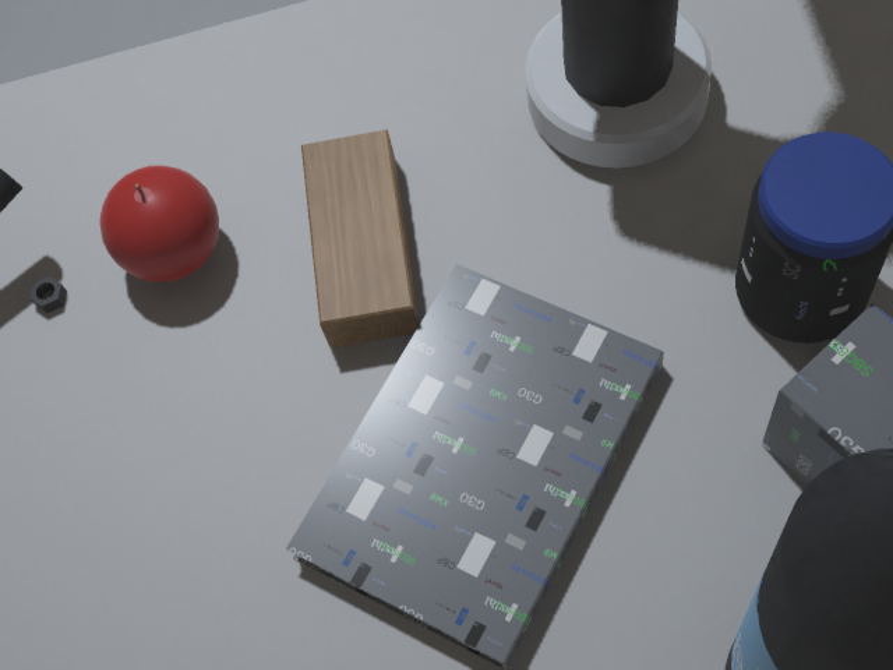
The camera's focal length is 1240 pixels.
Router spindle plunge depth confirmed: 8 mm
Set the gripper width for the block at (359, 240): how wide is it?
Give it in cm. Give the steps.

Depth ≈ 76.0 cm
Opposite edges: (311, 245), (405, 231)
Span in pixels = √((405 − 311)² + (245 − 231)²) = 95 px
Actual span = depth × span in pixels / focal length = 76.0 × 95 / 1240 = 5.8 cm
